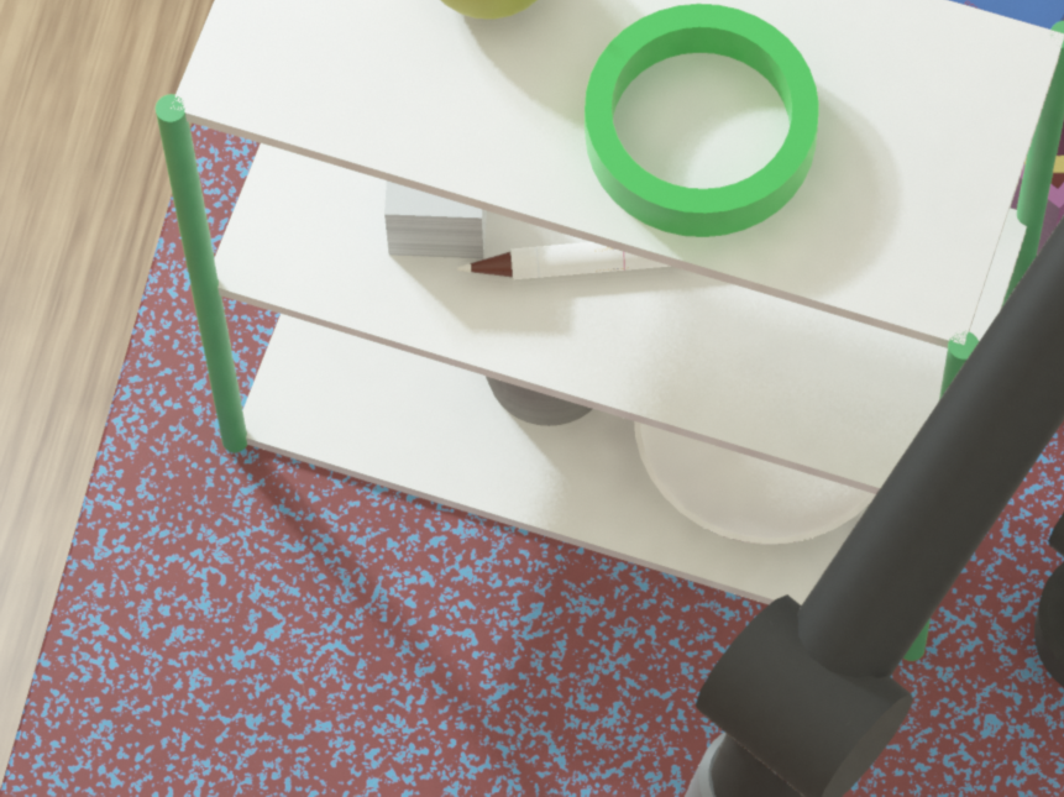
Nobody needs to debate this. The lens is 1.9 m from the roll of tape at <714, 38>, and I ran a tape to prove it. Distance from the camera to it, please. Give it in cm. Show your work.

Depth = 190.0 cm (your figure)
So the depth is 190.0 cm.
